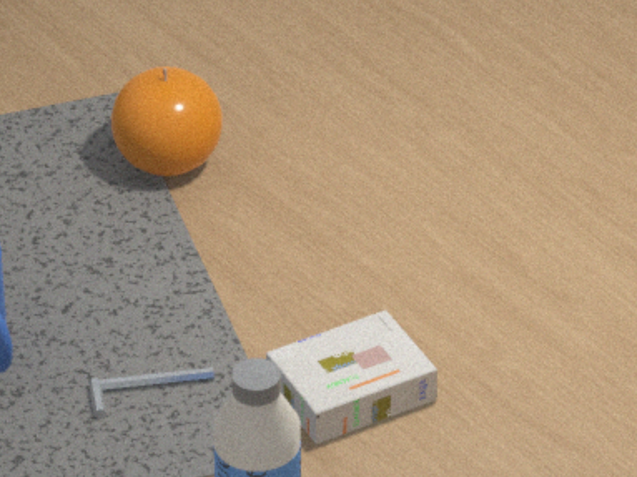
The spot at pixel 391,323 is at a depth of 2.5 m.
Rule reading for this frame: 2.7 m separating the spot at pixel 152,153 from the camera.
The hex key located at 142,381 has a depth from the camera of 2.6 m.
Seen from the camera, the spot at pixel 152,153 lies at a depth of 2.7 m.
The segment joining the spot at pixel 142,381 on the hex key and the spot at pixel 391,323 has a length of 0.2 m.
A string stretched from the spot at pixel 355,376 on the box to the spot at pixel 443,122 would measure 0.3 m.
